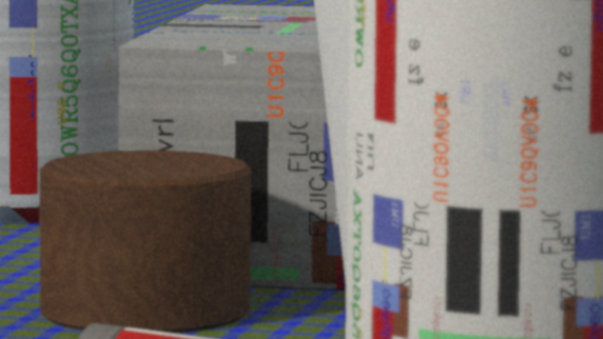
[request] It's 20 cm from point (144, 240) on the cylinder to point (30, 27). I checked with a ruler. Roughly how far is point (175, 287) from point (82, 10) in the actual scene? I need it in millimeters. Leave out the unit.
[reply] 210
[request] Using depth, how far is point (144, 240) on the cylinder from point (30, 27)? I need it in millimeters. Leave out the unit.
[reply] 200
